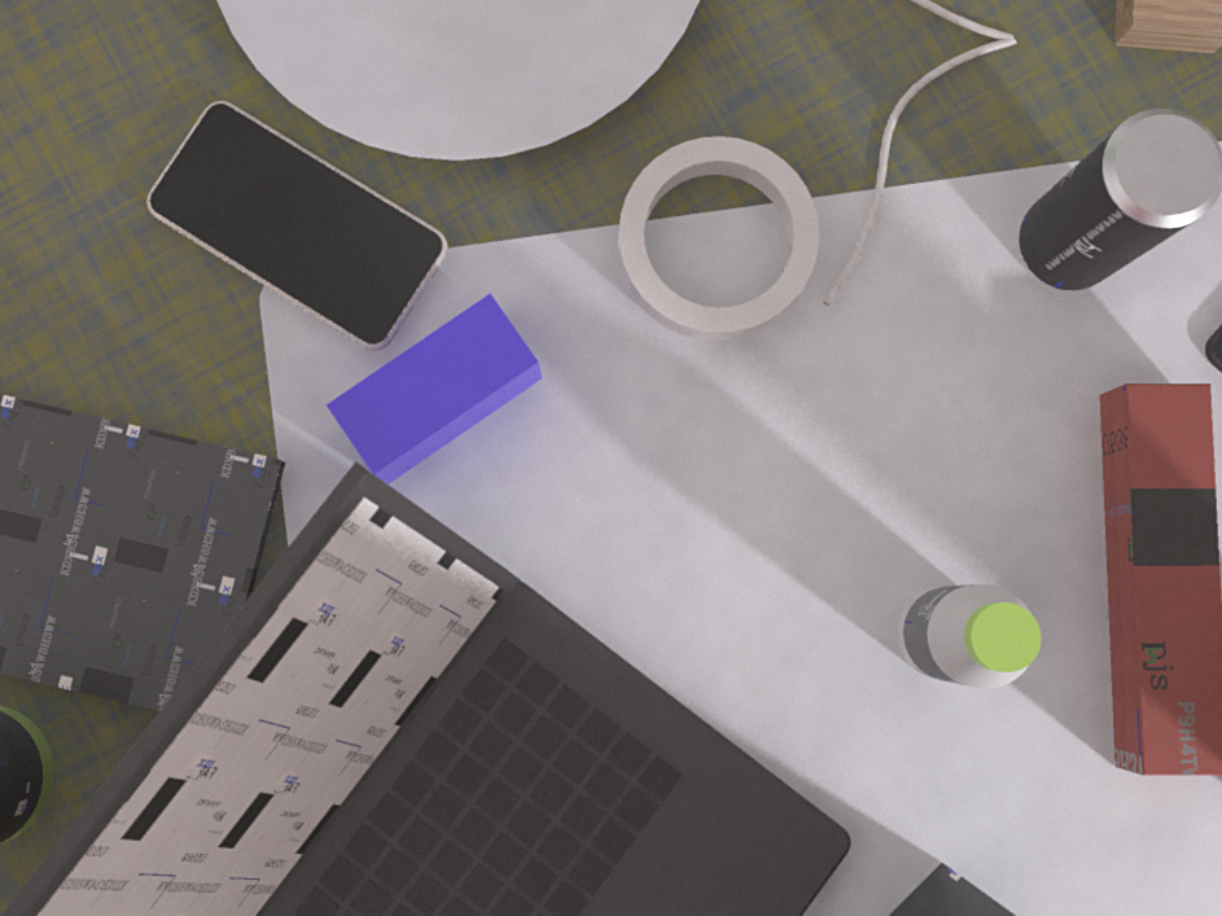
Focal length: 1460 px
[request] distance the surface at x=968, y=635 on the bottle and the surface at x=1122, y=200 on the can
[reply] 20 cm.
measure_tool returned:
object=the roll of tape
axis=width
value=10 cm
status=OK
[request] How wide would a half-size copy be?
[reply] 5 cm.
